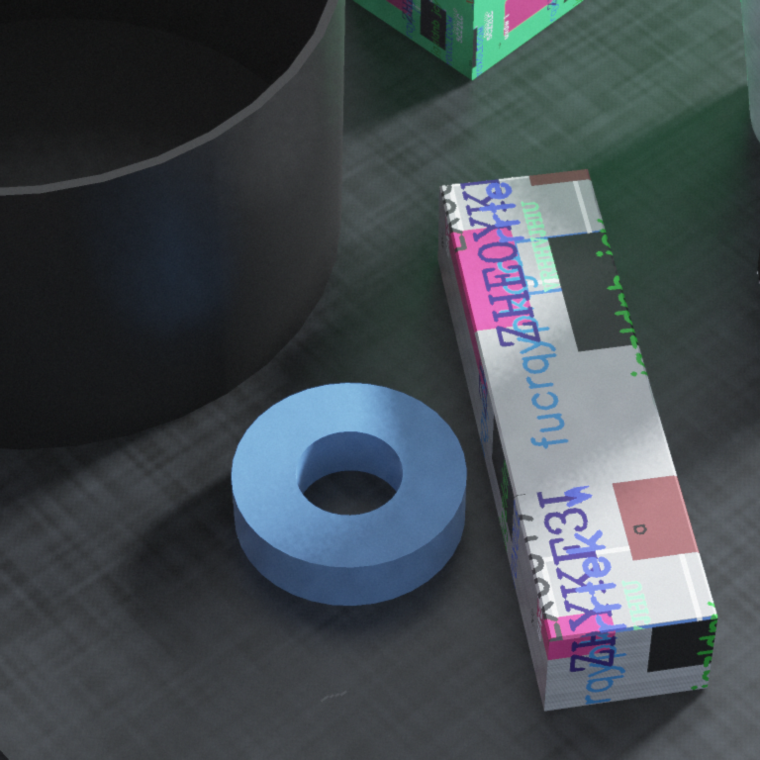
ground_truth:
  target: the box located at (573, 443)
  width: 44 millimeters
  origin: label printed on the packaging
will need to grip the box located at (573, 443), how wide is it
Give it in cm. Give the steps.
True span = 4.4 cm (your figure)
Answer: 4.4 cm
